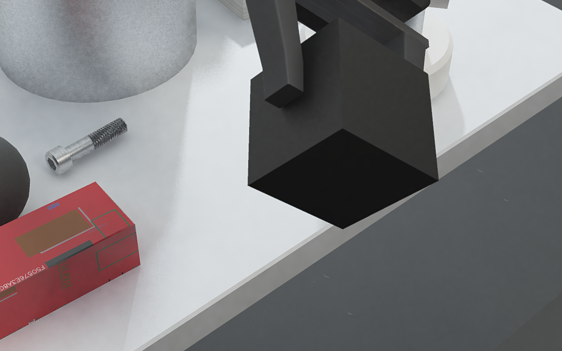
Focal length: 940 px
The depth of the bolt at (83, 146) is 66.4 cm.
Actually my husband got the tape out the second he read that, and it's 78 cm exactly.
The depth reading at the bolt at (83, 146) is 78 cm.
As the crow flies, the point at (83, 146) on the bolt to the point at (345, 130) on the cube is 40.2 cm.
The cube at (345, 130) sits 42.8 cm from the camera.
